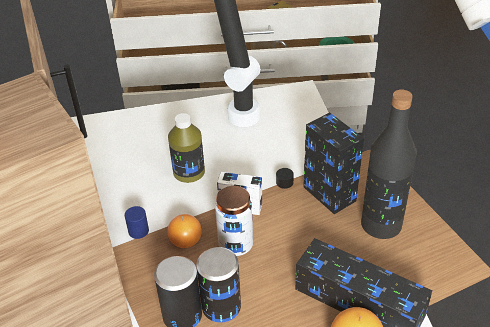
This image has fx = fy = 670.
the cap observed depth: 51.7 inches
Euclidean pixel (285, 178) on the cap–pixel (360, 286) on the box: 12.6 inches
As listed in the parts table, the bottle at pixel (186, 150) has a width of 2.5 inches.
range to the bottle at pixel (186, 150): 50.8 inches
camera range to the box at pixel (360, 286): 41.9 inches
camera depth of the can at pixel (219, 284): 40.6 inches
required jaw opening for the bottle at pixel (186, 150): 2.5 inches
